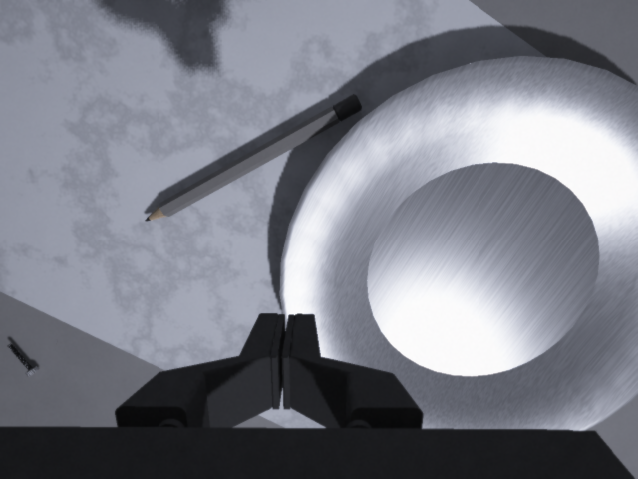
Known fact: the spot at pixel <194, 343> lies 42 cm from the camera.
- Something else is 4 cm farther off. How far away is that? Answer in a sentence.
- Going by the figure you gave, it's 46 cm.
